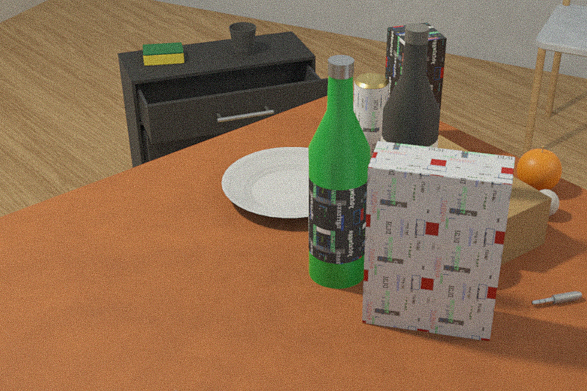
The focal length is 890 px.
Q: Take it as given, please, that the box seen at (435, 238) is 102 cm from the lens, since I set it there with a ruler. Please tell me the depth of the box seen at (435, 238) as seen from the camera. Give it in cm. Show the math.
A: Distance ≈ 102.0 cm (as stated)
So the depth is 102.0 cm.
